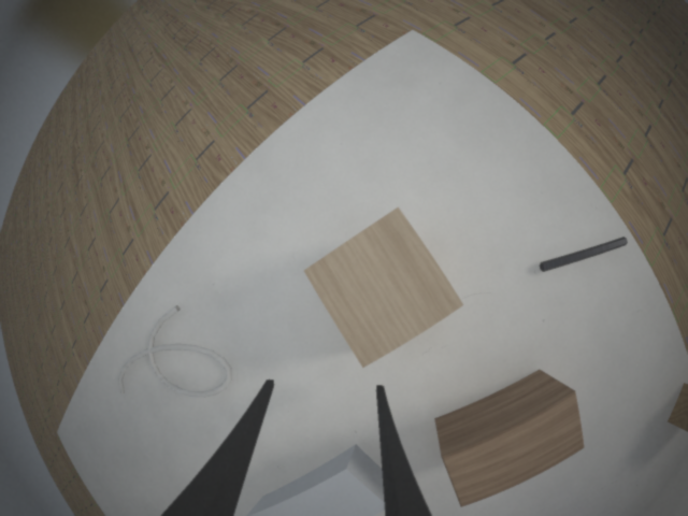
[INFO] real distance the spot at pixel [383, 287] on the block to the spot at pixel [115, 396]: 10.9 inches
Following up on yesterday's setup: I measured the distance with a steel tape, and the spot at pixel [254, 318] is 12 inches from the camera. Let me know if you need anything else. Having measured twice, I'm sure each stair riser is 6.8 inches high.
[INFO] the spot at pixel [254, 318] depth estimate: 12 inches
